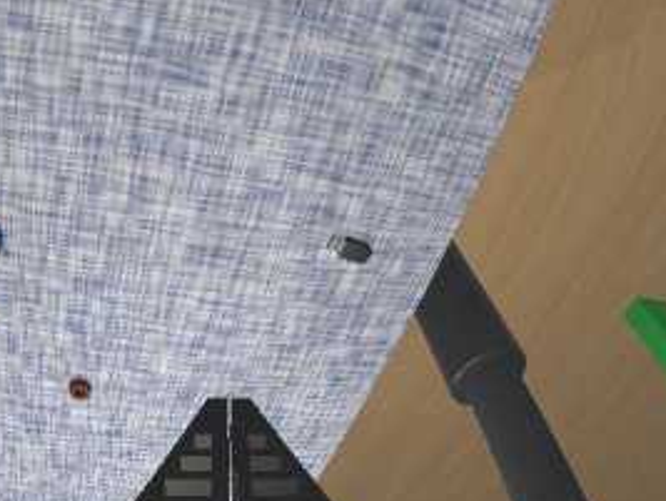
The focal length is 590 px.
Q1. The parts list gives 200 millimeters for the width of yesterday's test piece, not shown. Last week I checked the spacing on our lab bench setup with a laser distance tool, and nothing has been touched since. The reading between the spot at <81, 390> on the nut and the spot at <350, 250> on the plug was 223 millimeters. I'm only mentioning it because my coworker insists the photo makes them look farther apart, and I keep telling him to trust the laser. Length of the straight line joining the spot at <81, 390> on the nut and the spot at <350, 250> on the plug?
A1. 223 millimeters.

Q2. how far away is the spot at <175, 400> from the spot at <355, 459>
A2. 1033 millimeters.

